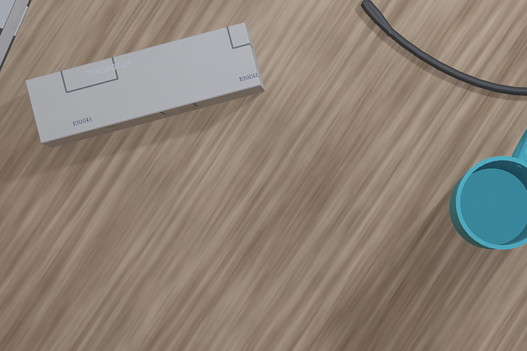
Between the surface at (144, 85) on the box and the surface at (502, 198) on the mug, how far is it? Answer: Around 288 mm
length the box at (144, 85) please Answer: Around 174 mm
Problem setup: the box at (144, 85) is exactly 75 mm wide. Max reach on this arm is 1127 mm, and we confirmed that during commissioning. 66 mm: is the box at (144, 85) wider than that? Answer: Yes
